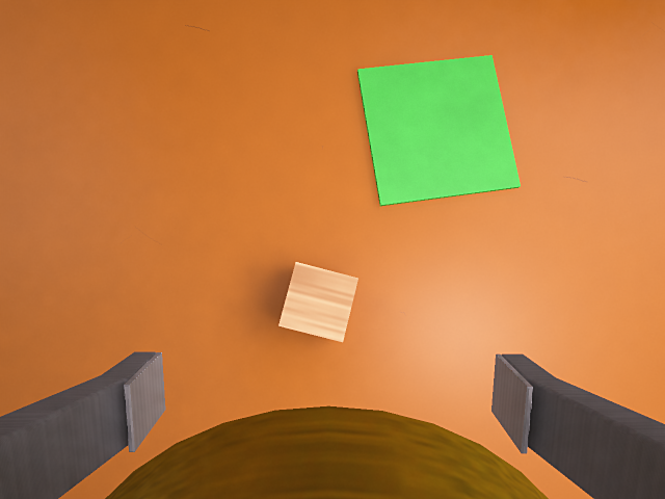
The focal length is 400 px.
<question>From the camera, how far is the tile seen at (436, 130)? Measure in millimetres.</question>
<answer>305 mm</answer>
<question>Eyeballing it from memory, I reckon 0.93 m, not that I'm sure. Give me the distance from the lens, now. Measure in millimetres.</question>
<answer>305 mm</answer>
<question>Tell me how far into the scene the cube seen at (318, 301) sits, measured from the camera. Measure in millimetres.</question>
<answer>245 mm</answer>
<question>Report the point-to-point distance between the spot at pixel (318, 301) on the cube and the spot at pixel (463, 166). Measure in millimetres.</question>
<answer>153 mm</answer>
